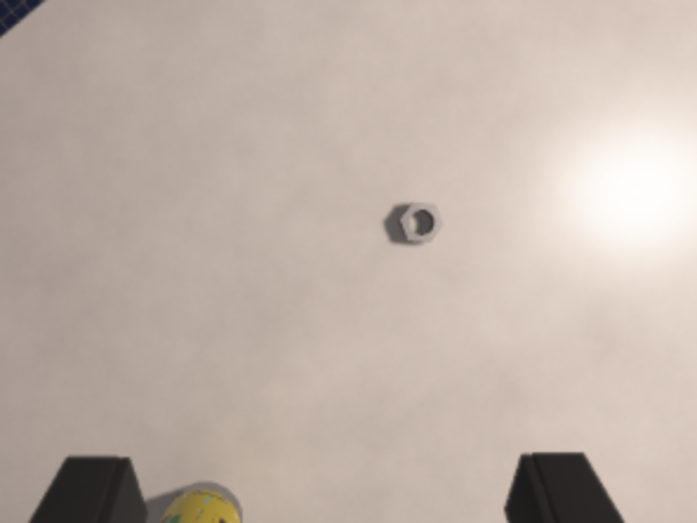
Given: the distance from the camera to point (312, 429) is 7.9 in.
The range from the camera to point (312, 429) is 7.9 in.
